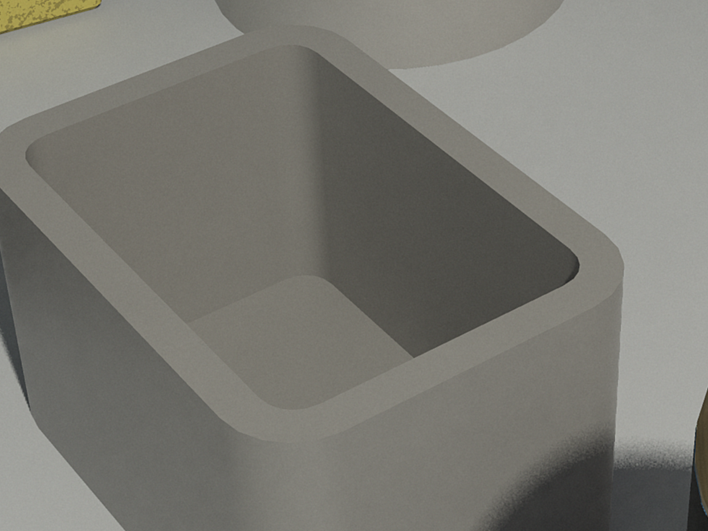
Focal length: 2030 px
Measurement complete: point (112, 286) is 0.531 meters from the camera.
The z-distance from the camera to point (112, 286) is 0.531 meters.
